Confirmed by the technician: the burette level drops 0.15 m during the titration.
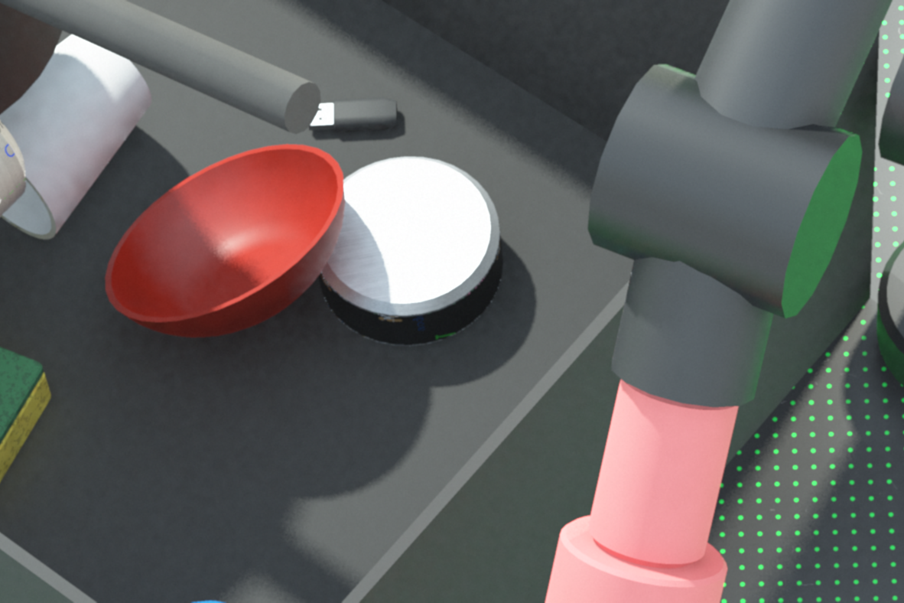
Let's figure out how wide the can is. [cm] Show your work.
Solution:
Depth ≈ 183.9 cm
Edges: (340, 233), (501, 275)
Apparent size = sqrt((501 - 340)^2 + (275 - 233)^2) = 166 px
Focal length ≈ 4060 px
Real size = depth * apparent size / focal length = 183.9 * 166 / 4060 = 7.5 cm
